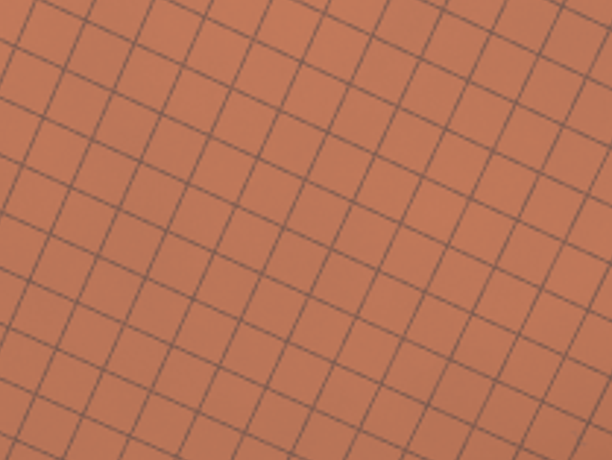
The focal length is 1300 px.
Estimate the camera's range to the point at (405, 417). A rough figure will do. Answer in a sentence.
It's roughly 0.23 m from the lens.
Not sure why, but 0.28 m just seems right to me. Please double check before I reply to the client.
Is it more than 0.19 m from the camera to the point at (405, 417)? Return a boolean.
true
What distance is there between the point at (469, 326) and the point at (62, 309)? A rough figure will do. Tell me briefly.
Around 0.07 m, point to point.
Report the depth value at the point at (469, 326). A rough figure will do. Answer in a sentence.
That's 0.22 m.
